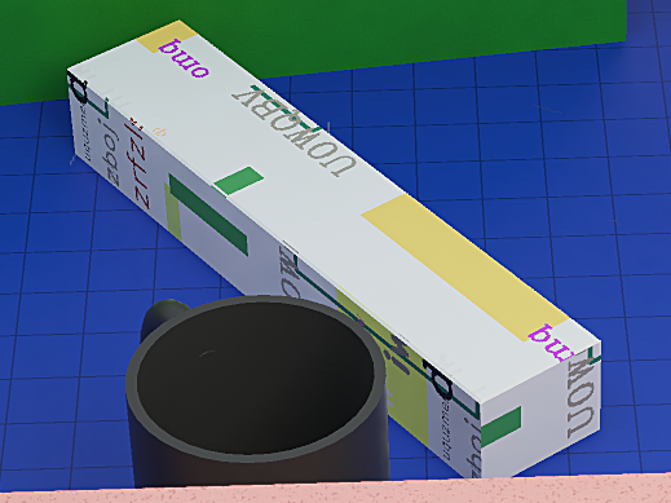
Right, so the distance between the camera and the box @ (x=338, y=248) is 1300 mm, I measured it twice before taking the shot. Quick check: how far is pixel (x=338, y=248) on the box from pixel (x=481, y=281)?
58 mm

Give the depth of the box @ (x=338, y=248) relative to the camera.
1300 mm

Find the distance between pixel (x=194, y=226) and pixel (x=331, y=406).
203 mm

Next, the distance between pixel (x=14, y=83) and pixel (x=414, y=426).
279 mm

